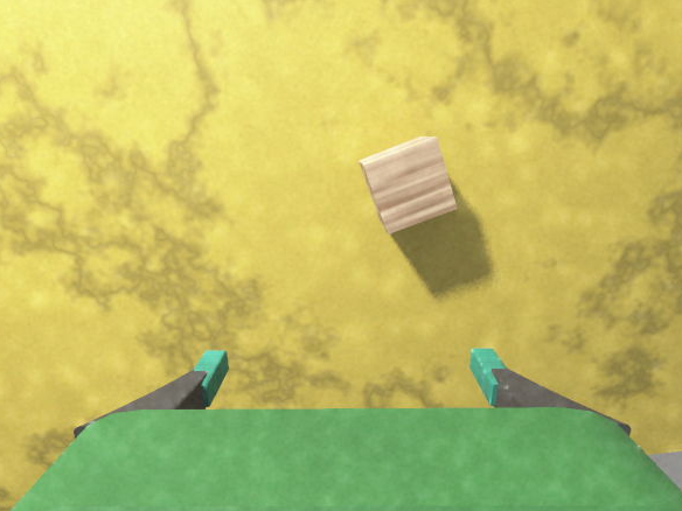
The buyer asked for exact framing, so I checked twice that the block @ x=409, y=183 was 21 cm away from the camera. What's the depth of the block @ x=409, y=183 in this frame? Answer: 21 cm
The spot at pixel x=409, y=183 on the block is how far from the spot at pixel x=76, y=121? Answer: about 21 cm
